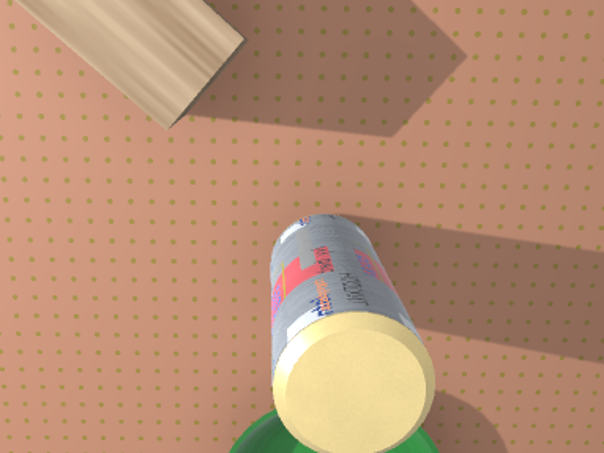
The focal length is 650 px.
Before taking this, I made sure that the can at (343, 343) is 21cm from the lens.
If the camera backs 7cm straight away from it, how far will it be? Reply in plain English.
That would be 28cm.
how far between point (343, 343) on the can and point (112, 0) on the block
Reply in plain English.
It comes to 15.6cm.
